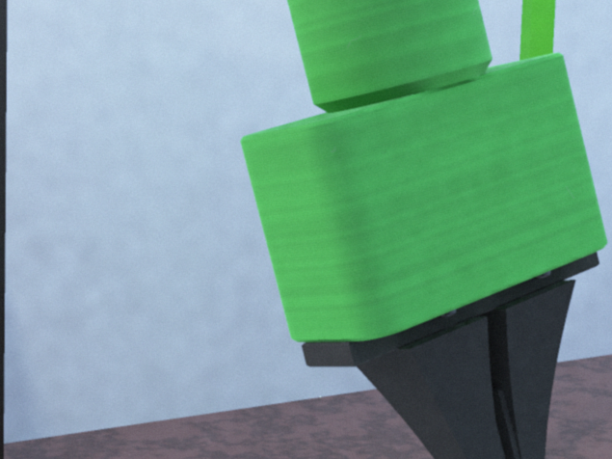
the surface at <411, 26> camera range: 0.379 m
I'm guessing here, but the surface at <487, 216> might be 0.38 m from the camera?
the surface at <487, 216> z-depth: 0.391 m
